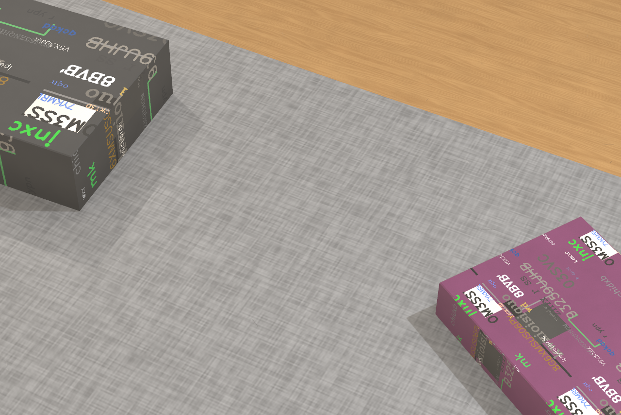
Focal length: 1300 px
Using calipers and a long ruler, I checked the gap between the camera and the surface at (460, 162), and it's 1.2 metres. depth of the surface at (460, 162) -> 1.2 metres.
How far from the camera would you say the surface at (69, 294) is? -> 1.081 metres.
